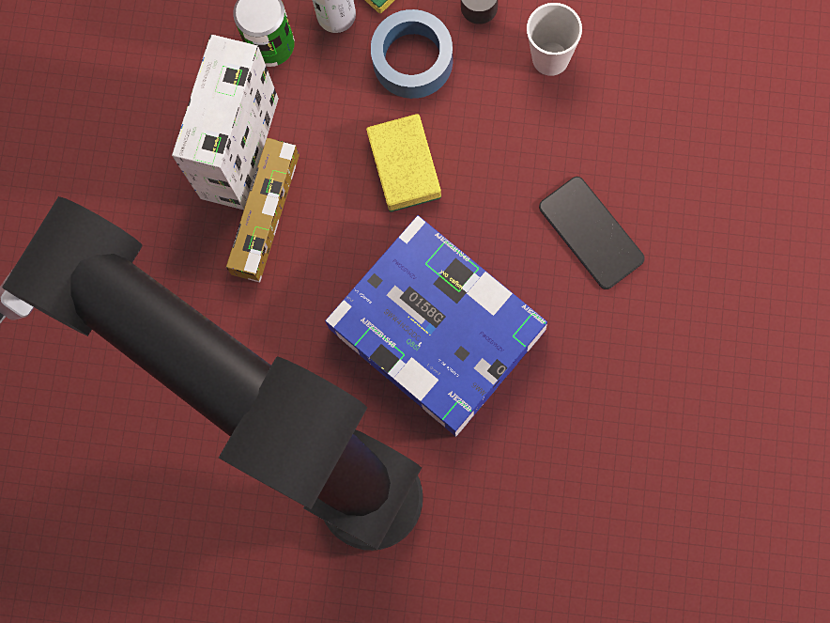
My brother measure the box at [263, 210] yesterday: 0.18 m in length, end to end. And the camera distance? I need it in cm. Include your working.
Physical span: about 18.0 cm (as stated)
Edge pixels: (242, 276), (284, 142)
Apparent span = sqrt((284 - 242)^2 + (276 - 142)^2) = 140 px
Focal length: about 1580 px
Depth = focal length * physical span / apparent span = 1580 * 18.0 / 140 = 203.1 cm
